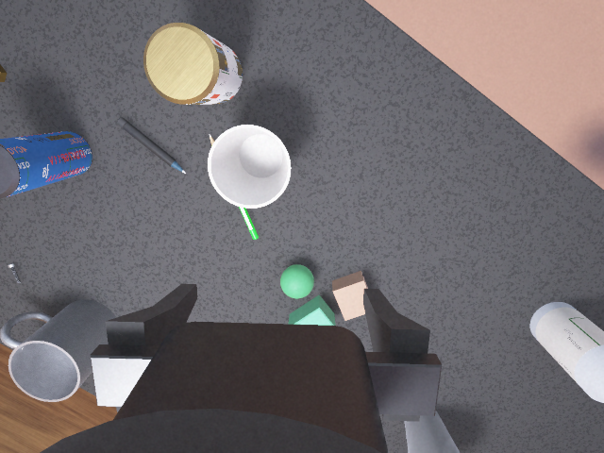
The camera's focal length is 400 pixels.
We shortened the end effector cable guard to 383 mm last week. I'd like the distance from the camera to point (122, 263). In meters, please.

0.535

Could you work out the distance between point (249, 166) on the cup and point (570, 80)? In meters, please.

1.187

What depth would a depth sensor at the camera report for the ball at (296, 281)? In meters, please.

0.489

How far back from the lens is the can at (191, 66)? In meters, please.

0.344

